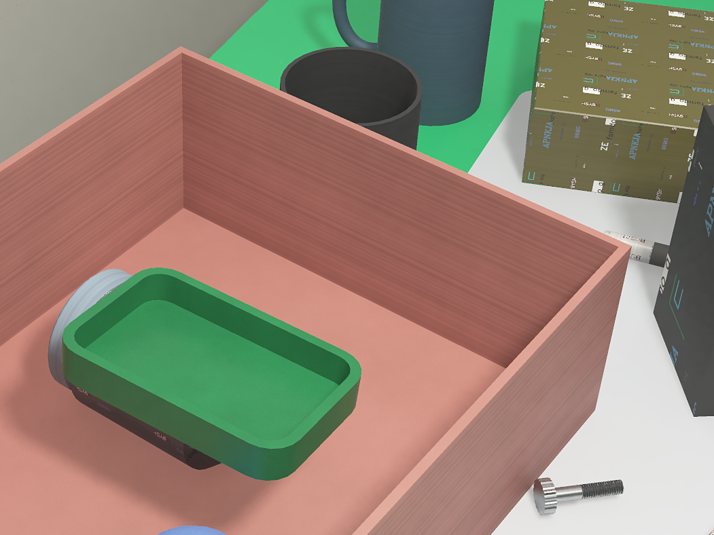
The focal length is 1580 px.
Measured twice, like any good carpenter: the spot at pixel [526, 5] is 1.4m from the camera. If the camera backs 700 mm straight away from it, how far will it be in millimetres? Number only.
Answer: 2100
